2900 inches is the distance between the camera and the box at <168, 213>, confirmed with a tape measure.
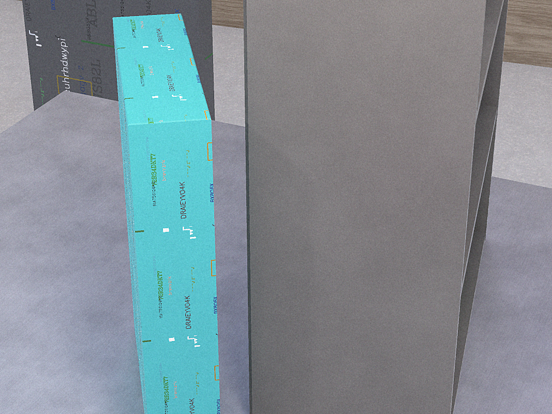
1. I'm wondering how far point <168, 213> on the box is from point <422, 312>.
~8 inches.
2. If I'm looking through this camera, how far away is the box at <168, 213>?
It looks closer to 32.8 inches, so I'd double-check that 2900 inches.
